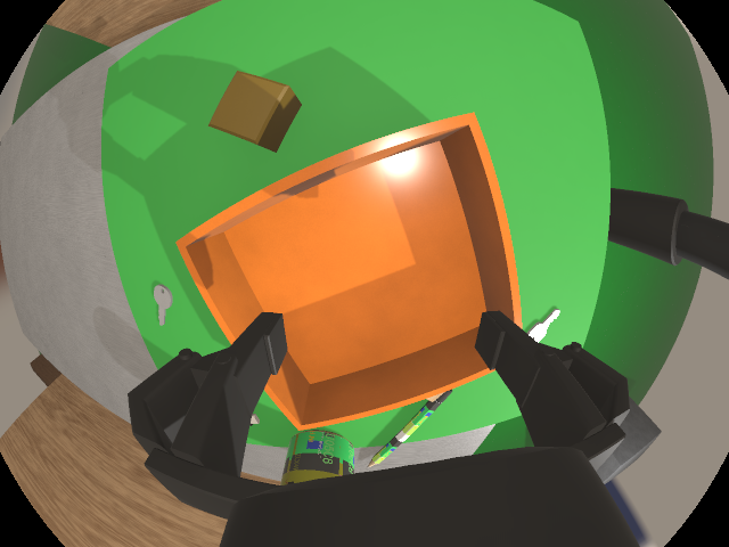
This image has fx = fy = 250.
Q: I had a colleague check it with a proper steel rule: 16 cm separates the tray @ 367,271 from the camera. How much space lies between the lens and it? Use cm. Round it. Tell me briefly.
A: Along the camera's viewing axis, the tray @ 367,271 is 16 cm out.
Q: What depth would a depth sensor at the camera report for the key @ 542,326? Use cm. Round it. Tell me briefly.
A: Seen from the camera, the key @ 542,326 lies at a depth of 18 cm.
